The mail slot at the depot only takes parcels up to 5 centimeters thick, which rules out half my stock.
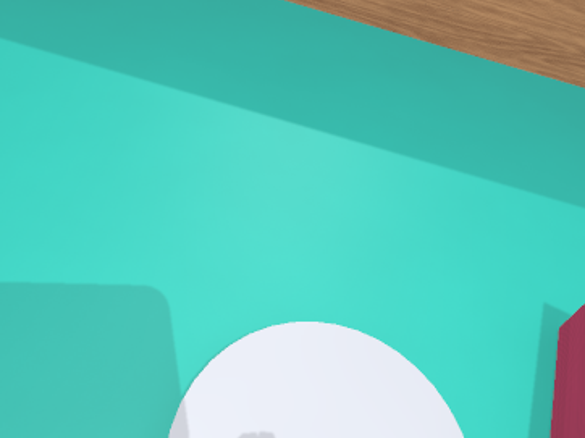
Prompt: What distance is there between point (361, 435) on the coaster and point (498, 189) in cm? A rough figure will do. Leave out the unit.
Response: 16

